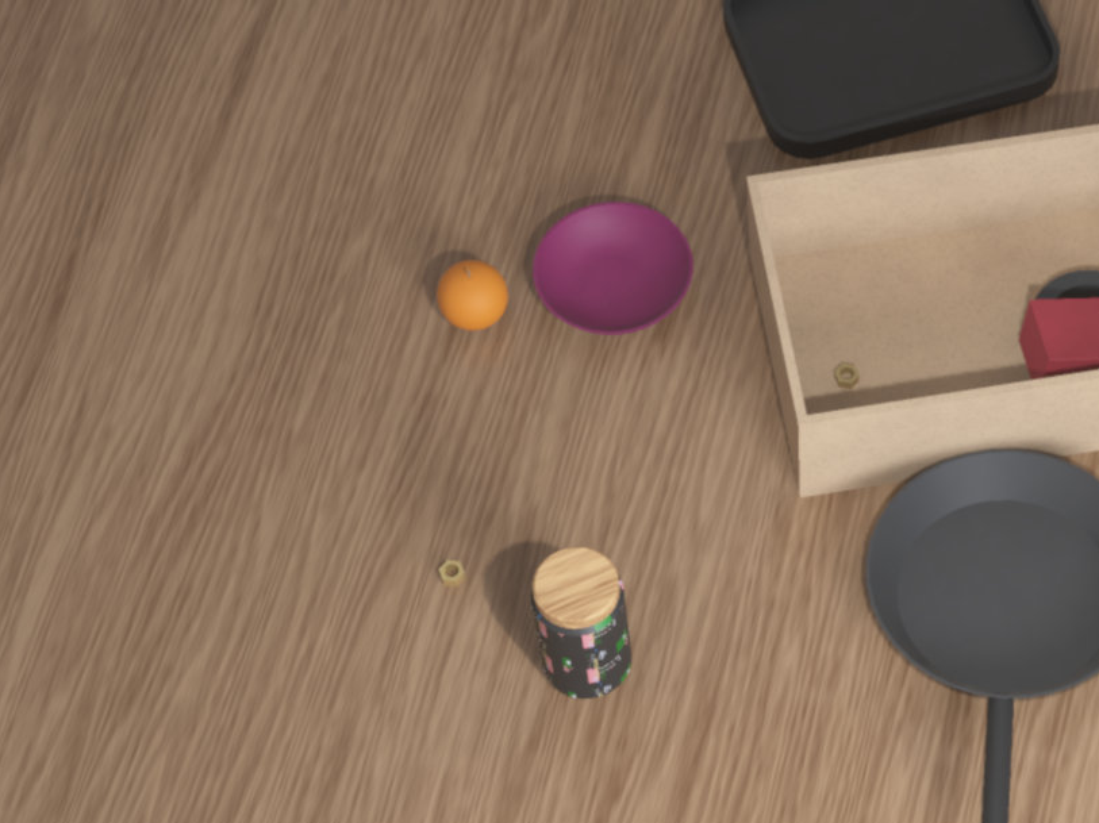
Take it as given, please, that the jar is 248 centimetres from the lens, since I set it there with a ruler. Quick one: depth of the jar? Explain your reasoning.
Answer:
Distance from the camera ≈ 248.0 cm (your figure)
Answer: 248.0 cm
